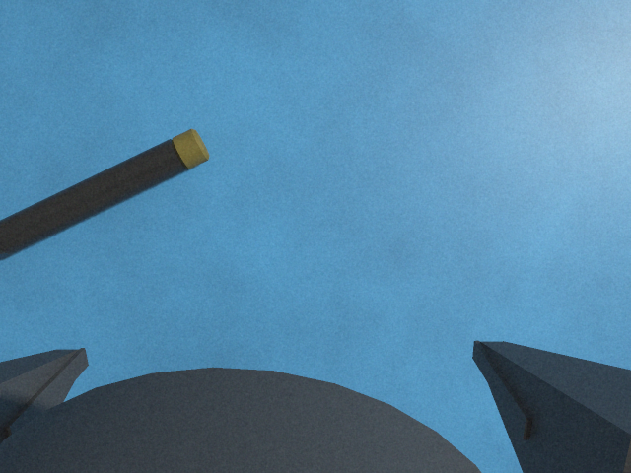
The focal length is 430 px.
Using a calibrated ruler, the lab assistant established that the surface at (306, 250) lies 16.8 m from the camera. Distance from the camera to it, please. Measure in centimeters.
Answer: 16.8 m can't be right. It looks like about 16.8 cm.
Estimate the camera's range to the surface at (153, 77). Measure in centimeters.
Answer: Roughly 16 cm.
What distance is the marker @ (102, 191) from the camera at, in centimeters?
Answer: Roughly 14.9 cm.
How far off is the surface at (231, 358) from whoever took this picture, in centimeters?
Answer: Roughly 16.8 cm.
